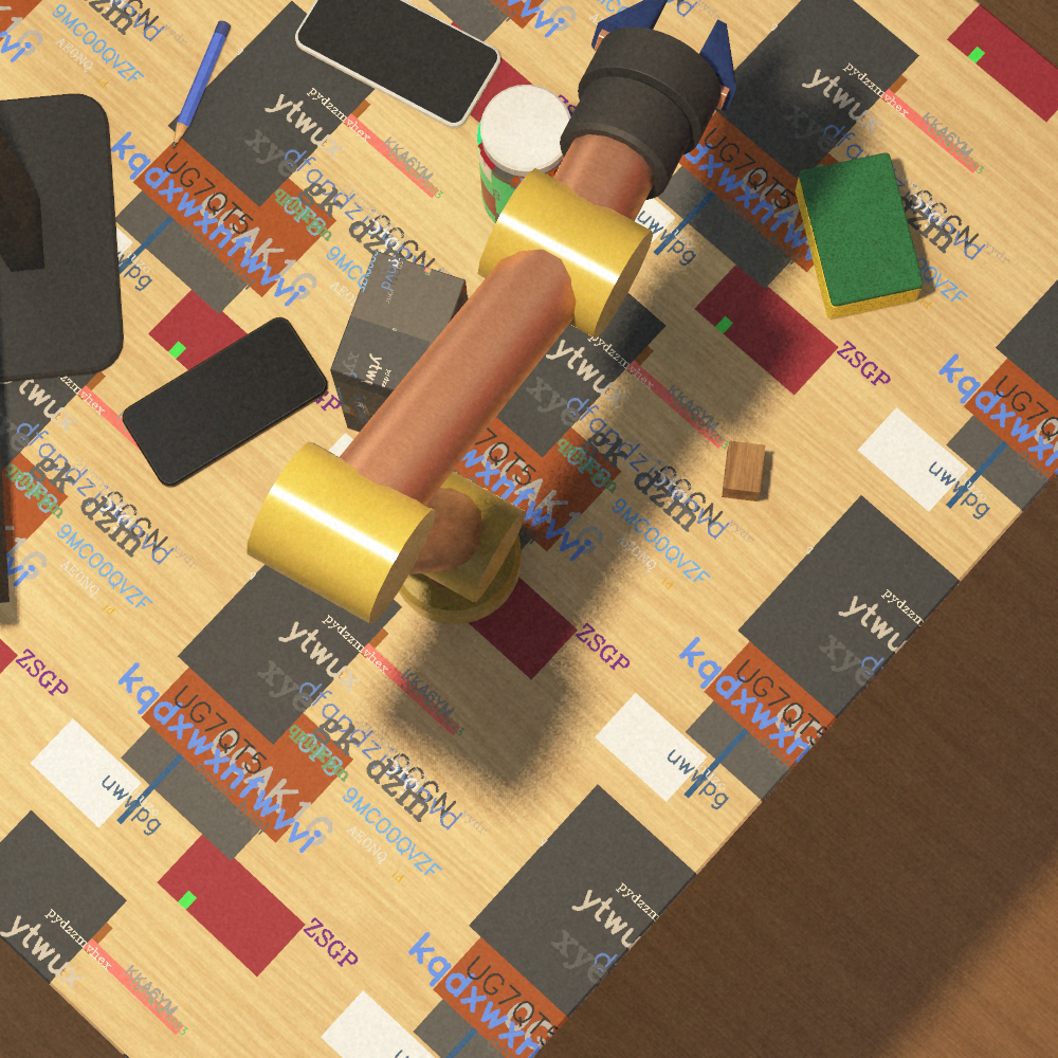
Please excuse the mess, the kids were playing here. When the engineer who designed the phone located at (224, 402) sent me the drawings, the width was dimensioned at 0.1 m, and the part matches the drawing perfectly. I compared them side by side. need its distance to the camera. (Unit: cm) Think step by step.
Physical size ~ 10.0 cm, as given
Edge pixels: (201, 362), (249, 440)
Apparent size = sqrt((249 - 201)**2 + (440 - 362)**2) = 92 px
Focal length ~ 2790 px
Distance from the camera = focal length * physical size / apparent size = 2790 * 10.0 / 92 = 303.3 cm
